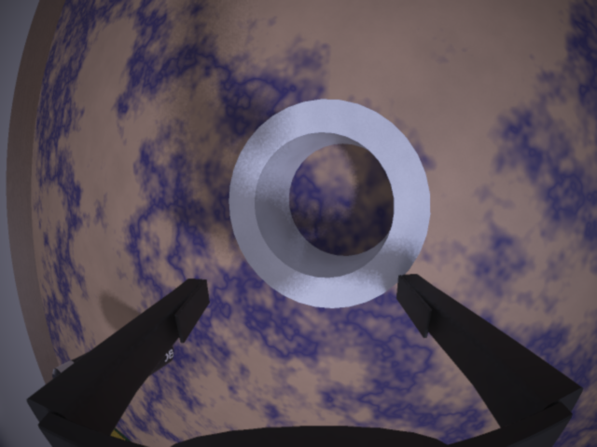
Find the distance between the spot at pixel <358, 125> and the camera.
13.4 cm
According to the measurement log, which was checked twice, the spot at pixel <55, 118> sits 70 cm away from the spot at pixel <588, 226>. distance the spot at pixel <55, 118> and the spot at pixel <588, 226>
70 cm
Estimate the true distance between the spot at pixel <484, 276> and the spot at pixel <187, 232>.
25.1 cm
